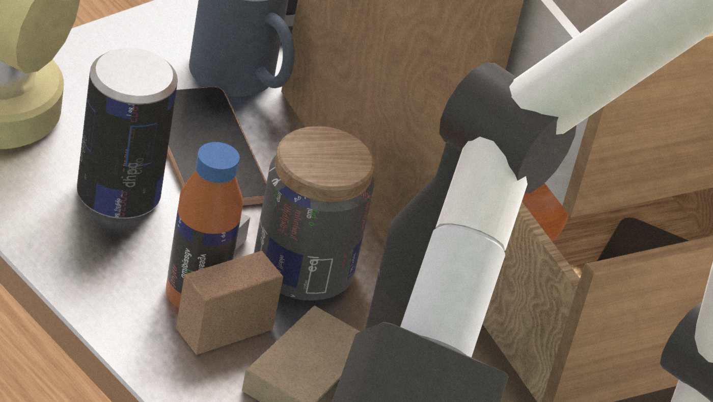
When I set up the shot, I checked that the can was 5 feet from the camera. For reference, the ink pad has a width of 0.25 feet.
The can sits 5 feet from the camera.
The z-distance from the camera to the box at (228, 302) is 5 feet.
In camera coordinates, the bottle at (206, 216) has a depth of 5 feet.
